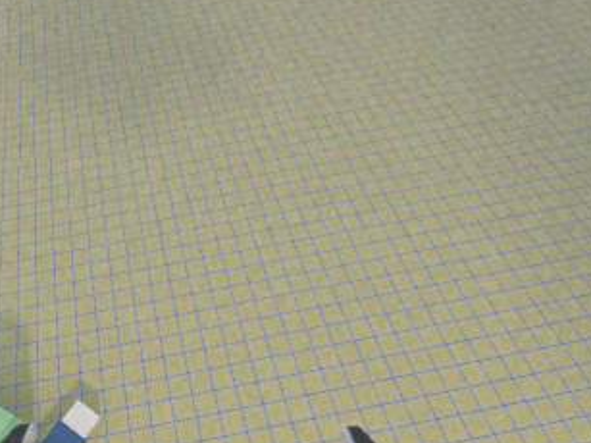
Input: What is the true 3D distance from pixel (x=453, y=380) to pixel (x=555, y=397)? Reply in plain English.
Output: Straight-line distance, pixel (x=453, y=380) to pixel (x=555, y=397): 54 mm.
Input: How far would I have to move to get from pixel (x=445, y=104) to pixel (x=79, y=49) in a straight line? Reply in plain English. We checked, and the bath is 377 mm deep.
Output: Straight-line distance, pixel (x=445, y=104) to pixel (x=79, y=49): 348 mm.
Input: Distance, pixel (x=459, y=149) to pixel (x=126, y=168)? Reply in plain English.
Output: Pixel (x=459, y=149) and pixel (x=126, y=168) are 267 mm apart.
